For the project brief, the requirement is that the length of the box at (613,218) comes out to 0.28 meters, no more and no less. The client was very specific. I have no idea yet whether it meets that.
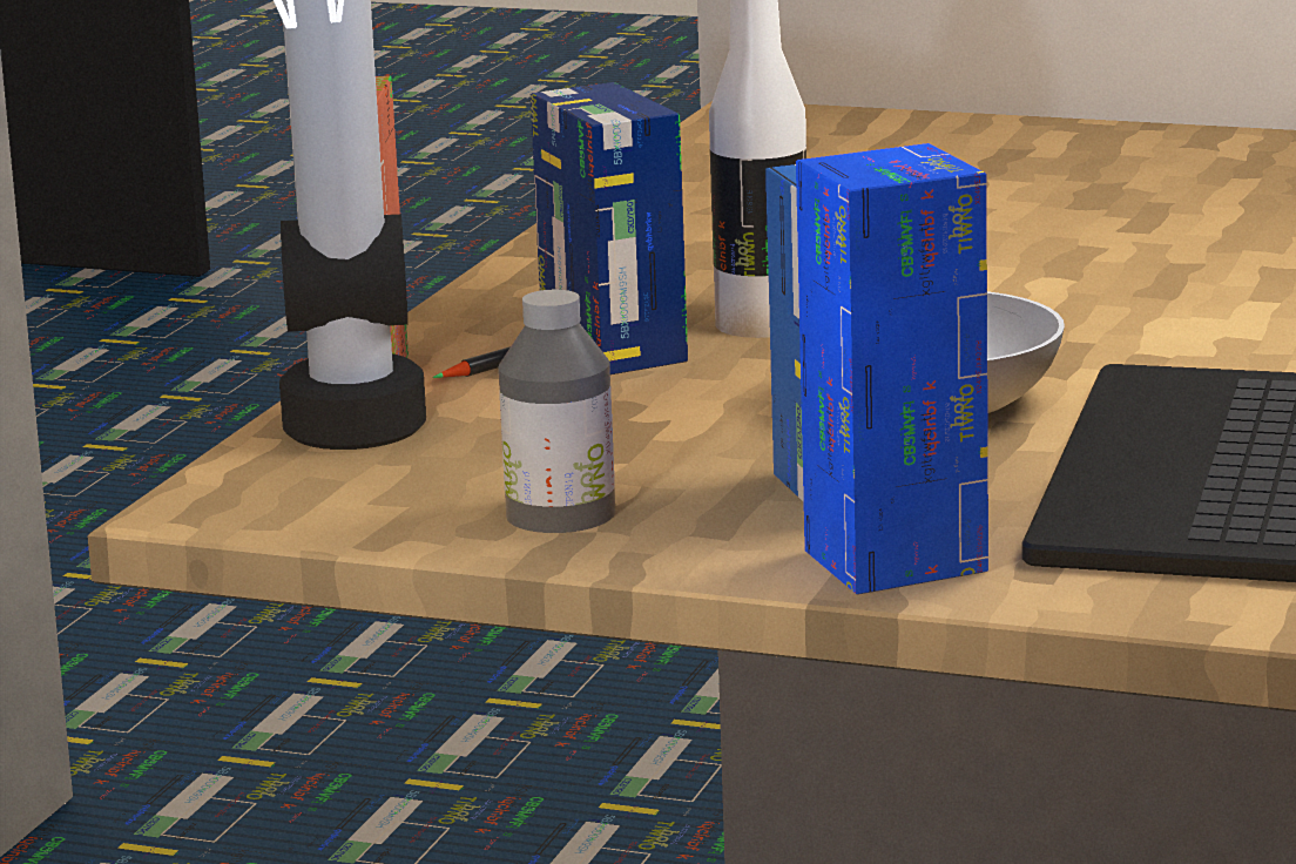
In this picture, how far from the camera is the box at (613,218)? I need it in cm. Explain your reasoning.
Actual size ≈ 17.9 cm
Endpoints: (603, 84), (617, 372)
Apparent size = √((617 - 603)² + (372 - 84)²) = 288 px
Focal length ≈ 3360 px
Distance = focal length × actual size / apparent size = 3360 × 17.9 / 288 = 208.8 cm
